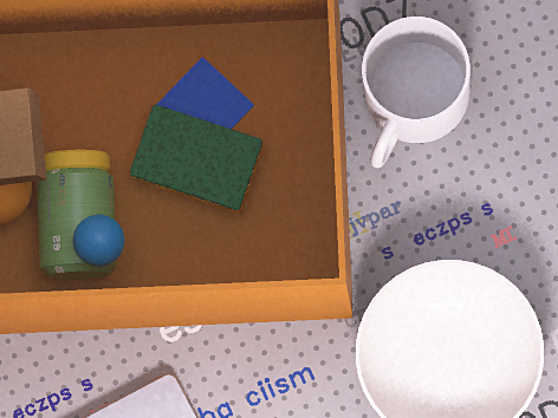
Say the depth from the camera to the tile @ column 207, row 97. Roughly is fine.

It's about 352 centimeters away.

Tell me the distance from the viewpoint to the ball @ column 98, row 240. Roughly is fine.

341 centimeters.

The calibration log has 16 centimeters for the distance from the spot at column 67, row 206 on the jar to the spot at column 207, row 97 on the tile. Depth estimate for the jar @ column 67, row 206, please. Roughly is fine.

The depth is 340 centimeters.

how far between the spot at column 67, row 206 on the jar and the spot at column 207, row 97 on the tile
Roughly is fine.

16 centimeters

